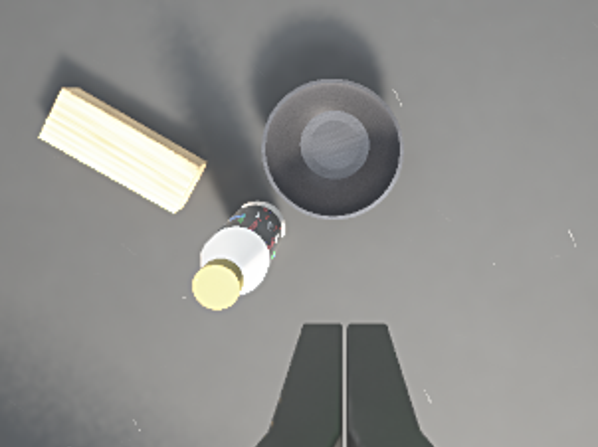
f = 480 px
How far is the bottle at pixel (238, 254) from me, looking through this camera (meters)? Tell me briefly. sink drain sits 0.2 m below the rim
Maybe 0.338 m.
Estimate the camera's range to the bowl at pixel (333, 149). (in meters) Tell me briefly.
The depth is 0.419 m.
